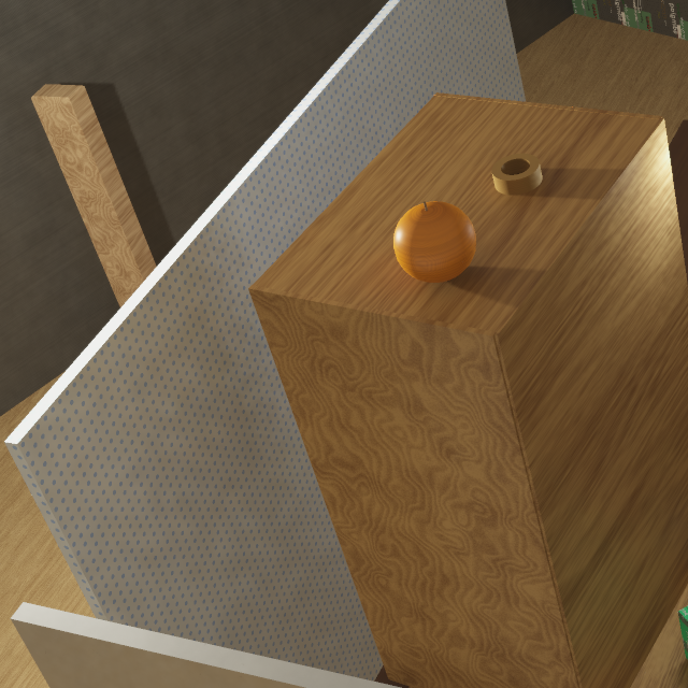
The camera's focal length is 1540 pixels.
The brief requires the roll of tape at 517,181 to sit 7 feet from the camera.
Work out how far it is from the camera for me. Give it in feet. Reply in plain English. It's 5.4 feet away.
